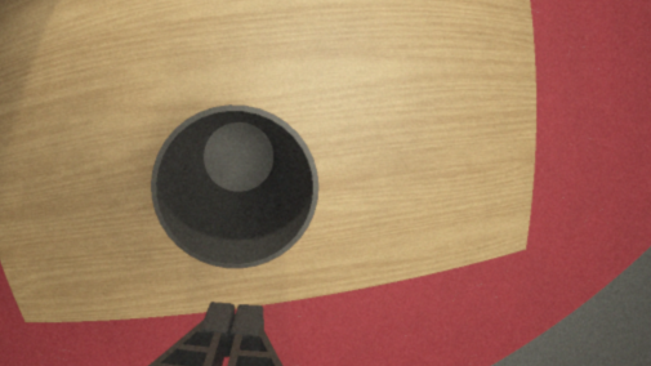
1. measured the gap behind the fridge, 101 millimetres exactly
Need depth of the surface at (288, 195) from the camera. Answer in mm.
232
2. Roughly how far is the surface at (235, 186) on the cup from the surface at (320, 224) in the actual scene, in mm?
82
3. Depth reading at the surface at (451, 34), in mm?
298
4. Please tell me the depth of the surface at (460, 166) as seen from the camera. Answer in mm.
331
